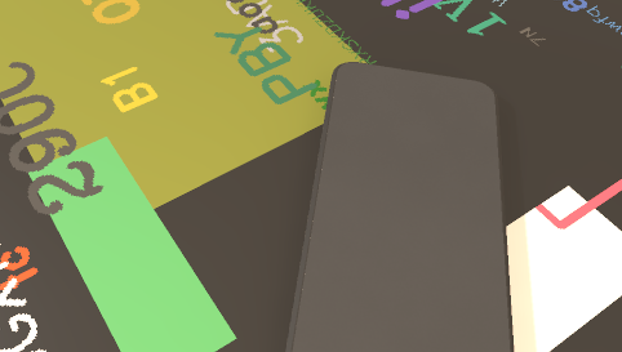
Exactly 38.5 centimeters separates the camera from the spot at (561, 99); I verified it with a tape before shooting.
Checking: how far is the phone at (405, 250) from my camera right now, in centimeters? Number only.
29.5
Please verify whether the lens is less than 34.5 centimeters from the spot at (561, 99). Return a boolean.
false
